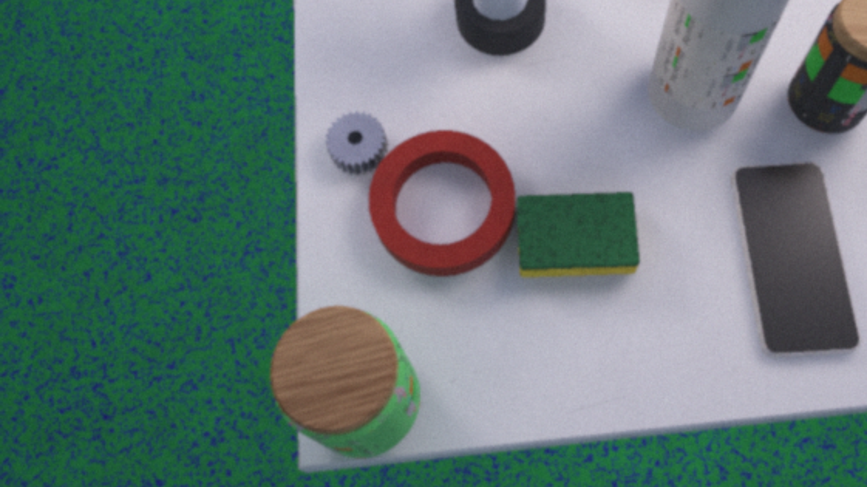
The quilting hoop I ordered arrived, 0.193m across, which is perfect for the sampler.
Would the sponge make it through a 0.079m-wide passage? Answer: Yep.
